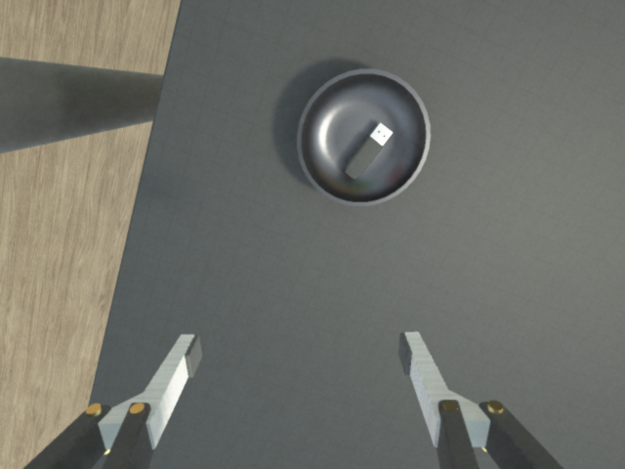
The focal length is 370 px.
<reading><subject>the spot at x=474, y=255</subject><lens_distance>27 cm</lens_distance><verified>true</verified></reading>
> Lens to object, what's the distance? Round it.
It's 27 cm.
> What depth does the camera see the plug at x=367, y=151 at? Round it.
23 cm from the camera.
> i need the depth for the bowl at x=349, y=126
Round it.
23 cm.
